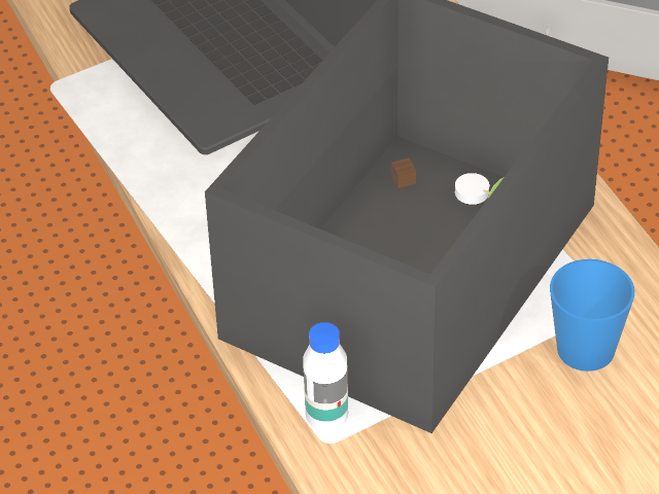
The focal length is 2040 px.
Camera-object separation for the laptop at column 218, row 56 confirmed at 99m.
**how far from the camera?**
Roughly 2.48m. The 99m figure must have the wrong number or unit.

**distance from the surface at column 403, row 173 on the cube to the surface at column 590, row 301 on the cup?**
0.29m

